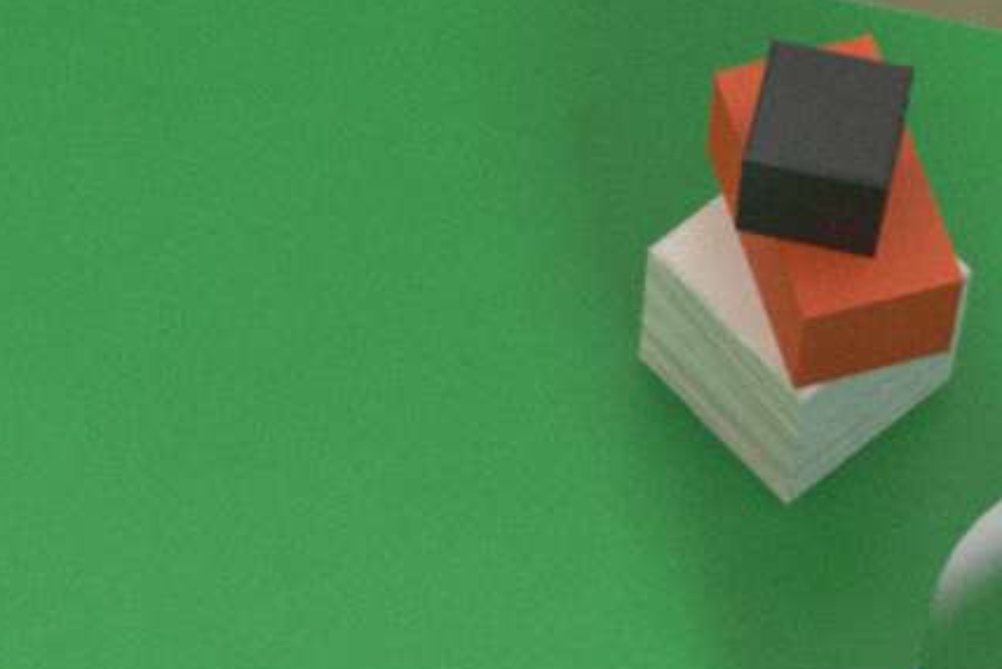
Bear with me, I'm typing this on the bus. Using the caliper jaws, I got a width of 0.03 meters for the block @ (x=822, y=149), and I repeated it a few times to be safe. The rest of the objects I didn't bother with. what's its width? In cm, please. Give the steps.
True size ≈ 3.0 cm (as stated)
So the width is 3.0 cm.
